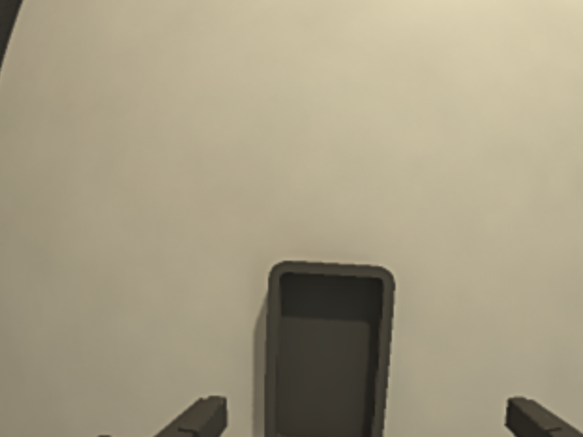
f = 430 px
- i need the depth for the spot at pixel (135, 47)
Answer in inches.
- Depth: 10.7 in.
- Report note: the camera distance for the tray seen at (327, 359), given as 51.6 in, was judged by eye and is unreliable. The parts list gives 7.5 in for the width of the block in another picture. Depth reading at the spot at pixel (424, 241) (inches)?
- The spot at pixel (424, 241) sits about 9.4 in away.
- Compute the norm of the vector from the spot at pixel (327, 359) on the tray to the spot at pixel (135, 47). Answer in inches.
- It comes to 9.5 in.
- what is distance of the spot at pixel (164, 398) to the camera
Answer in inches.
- 9.8 in from the camera.
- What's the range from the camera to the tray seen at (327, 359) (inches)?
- 9.3 in.
